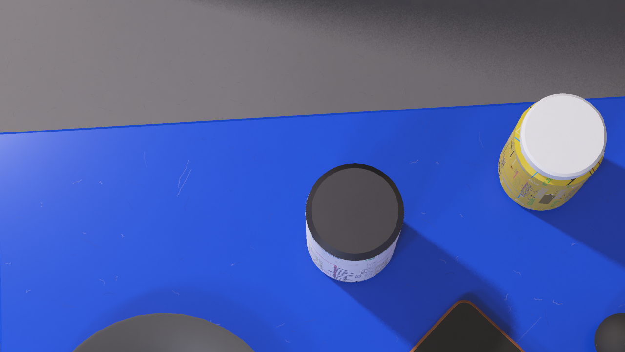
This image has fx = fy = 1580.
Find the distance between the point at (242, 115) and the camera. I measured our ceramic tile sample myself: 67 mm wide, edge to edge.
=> 1844 mm
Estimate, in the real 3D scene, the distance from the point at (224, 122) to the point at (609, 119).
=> 289 mm
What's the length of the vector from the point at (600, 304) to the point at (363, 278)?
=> 176 mm
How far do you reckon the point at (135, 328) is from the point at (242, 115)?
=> 730 mm
